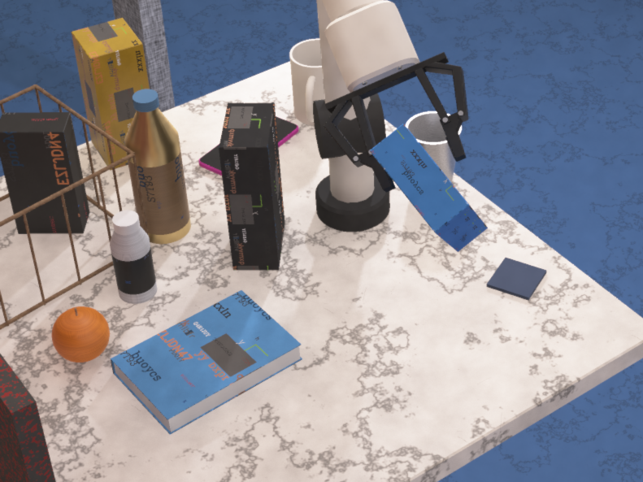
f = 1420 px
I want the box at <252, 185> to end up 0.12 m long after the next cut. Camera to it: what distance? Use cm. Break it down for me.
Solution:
True size ≈ 20.7 cm
Edges: (244, 102), (259, 269)
Size in the image = √((259 − 244)² + (269 − 102)²) = 168 px
Depth = focal length × true size ÷ size in the image = 1420 × 20.7 ÷ 168 = 175.0 cm
